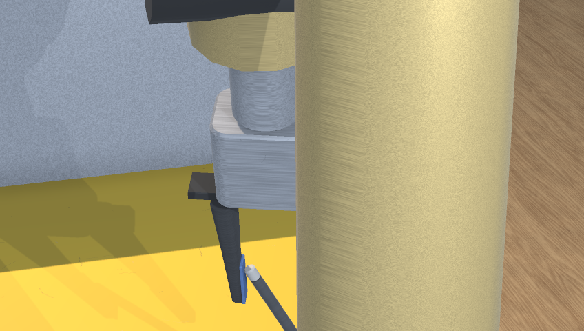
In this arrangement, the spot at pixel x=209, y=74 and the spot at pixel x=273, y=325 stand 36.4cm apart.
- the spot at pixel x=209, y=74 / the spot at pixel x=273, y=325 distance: 36.4cm.
